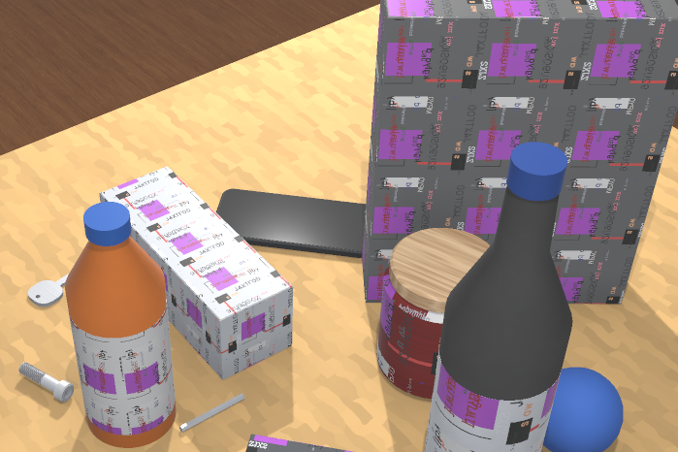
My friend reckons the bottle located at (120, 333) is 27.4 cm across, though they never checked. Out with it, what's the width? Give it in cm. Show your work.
Distance ≈ 78.7 cm
Opposite edges: (72, 332), (166, 316)
Size in the image = √((166 − 72)² + (332 − 316)²) = 95 px
Focal length ≈ 1150 px
Actual size = distance × size in the image ÷ focal length = 78.7 × 95 ÷ 1150 = 6.5 cm
